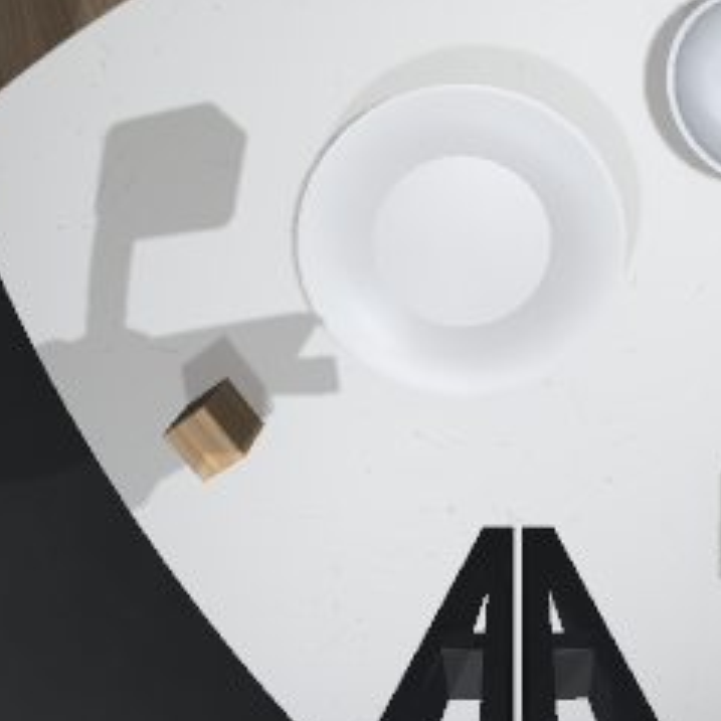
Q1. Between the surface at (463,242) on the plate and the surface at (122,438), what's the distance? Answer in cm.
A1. Roughly 24.1 centimeters in a straight line.

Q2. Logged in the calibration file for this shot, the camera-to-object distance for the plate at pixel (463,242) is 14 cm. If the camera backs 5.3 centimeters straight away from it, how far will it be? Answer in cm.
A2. That comes to 19.3 centimeters.

